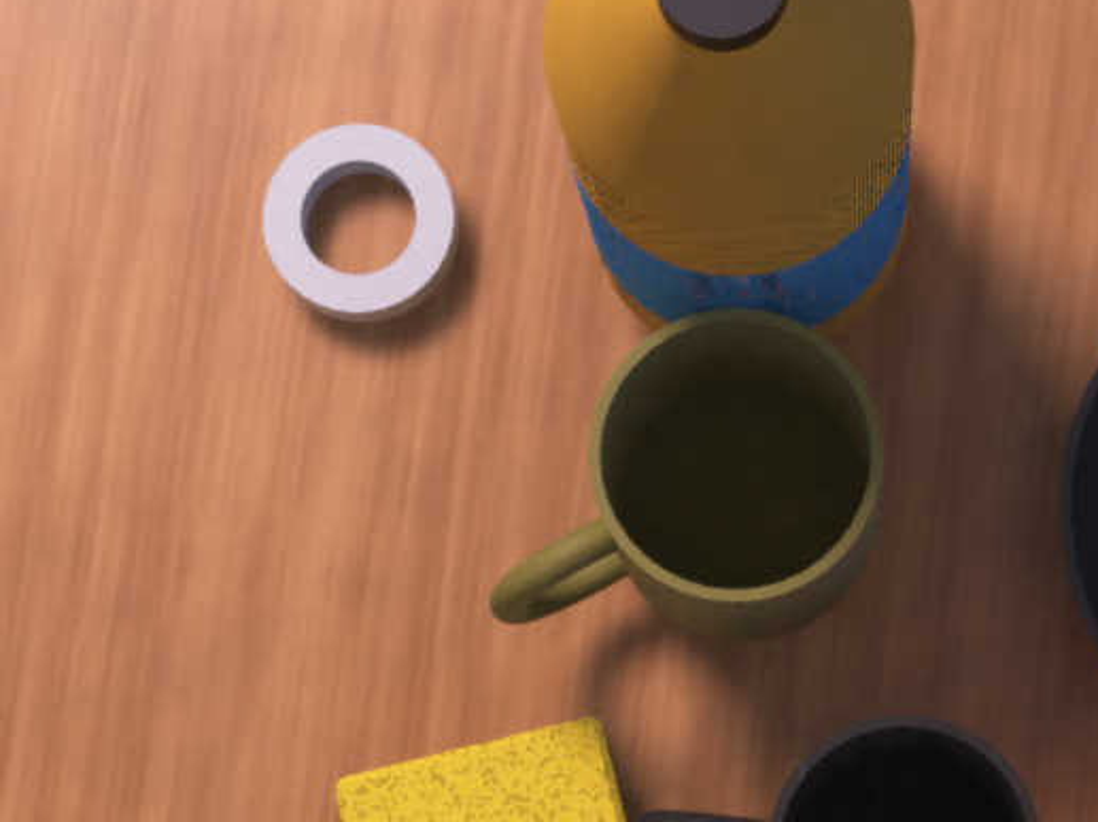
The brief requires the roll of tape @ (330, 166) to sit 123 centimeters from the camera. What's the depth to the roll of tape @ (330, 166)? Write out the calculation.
Real size: about 5.1 cm
Opposite edges: (281, 271), (441, 174)
Apparent size = sqrt((441 - 281)^2 + (271 - 174)^2) = 187 px
Focal length: about 5380 px
Distance = focal length * real size / apparent size = 5380 * 5.1 / 187 = 146.7 cm
